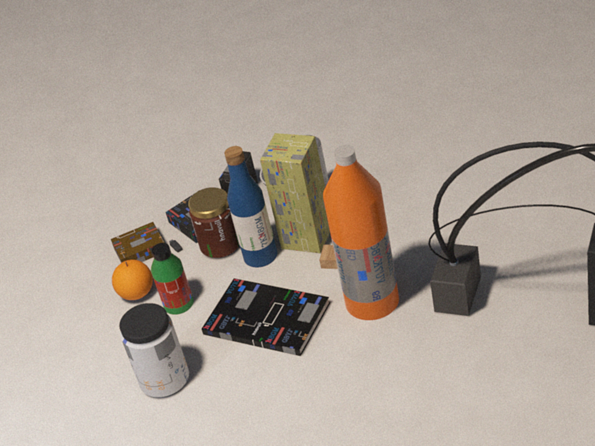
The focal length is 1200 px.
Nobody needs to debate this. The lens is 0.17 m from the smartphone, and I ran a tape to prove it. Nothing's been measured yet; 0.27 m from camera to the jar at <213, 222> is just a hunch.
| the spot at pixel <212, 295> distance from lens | 2.03 m |
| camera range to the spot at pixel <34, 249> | 2.21 m |
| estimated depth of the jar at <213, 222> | 2.04 m |
